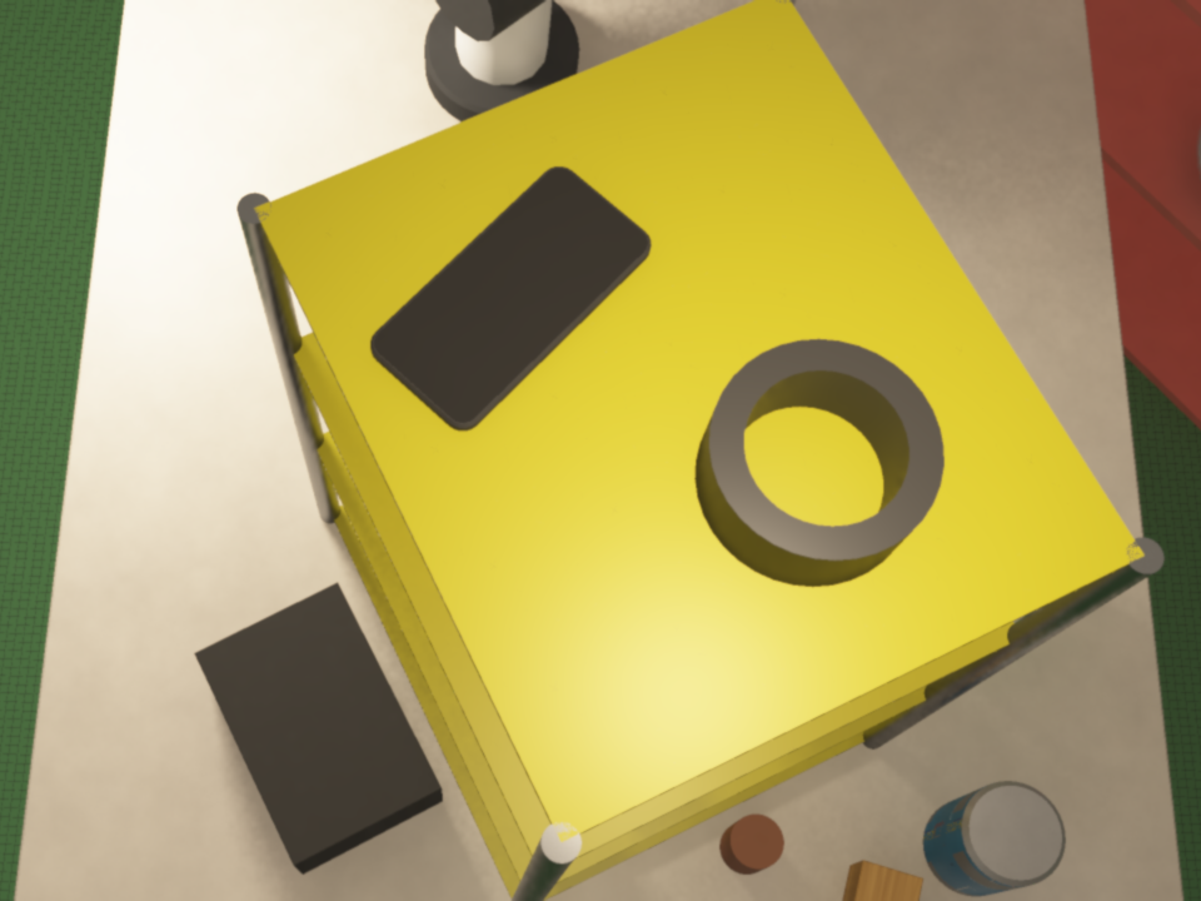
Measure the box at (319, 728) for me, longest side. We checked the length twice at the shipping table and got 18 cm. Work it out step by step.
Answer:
Real size = 18.0 cm (given)
There's nothing to calculate: the length is 18.0 cm.
